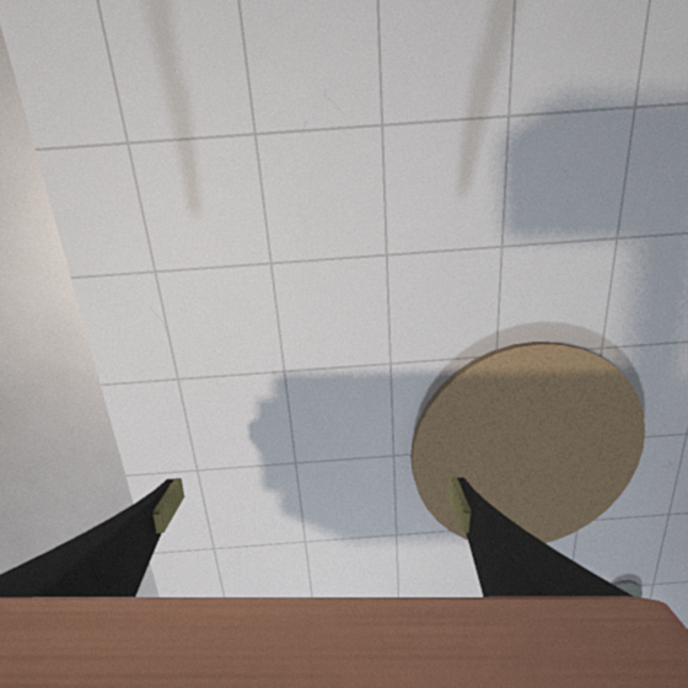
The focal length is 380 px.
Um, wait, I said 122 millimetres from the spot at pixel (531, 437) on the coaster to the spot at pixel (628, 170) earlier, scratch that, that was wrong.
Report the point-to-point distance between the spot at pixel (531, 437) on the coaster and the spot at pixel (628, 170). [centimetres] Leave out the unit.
10.6

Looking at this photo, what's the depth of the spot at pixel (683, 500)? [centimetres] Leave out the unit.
17.7

